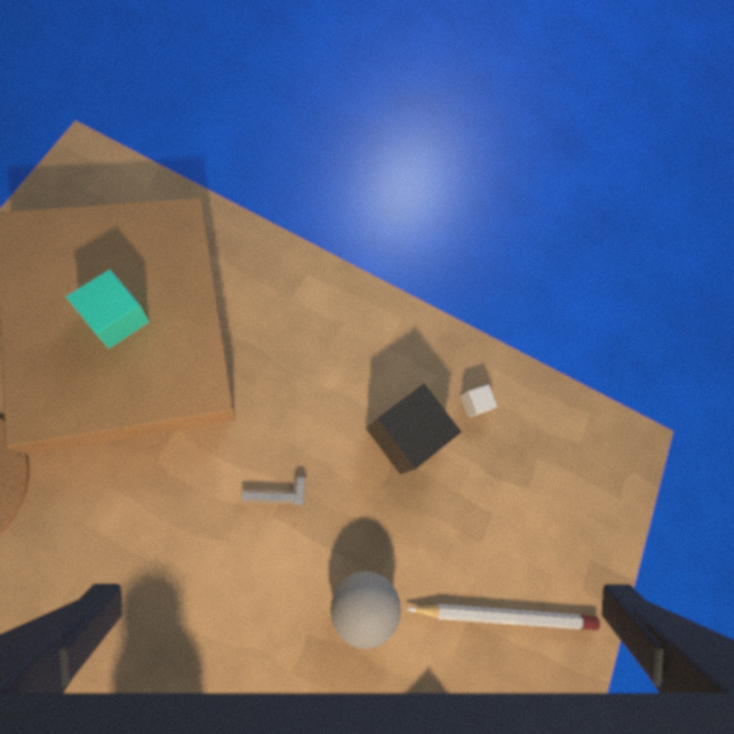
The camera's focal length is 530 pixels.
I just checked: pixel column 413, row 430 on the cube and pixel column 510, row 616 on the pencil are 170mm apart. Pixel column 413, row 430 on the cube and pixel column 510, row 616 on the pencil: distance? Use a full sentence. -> A string stretched from pixel column 413, row 430 on the cube to pixel column 510, row 616 on the pencil would measure 170mm.
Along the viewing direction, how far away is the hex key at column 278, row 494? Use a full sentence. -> The hex key at column 278, row 494 has a depth from the camera of 416mm.
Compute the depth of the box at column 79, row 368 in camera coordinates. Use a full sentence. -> Relative to the camera, the box at column 79, row 368 sits at a depth of 380mm.
